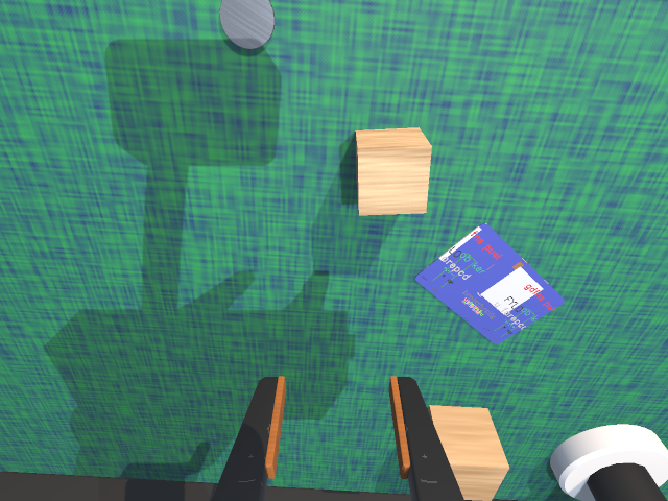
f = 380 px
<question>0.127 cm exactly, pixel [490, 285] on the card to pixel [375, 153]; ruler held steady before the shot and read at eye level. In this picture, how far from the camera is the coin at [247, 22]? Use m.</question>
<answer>0.163 m</answer>
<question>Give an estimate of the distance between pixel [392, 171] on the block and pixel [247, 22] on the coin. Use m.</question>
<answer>0.09 m</answer>
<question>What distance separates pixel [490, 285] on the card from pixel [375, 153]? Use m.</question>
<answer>It looks closer to 0.127 m, so I'd double-check that 0.127 cm.</answer>
